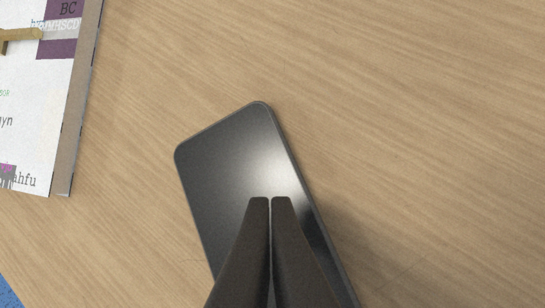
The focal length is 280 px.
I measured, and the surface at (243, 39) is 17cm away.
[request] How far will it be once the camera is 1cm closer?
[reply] 16cm
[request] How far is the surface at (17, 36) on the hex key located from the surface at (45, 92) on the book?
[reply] 5.1cm
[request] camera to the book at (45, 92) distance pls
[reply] 20.1cm
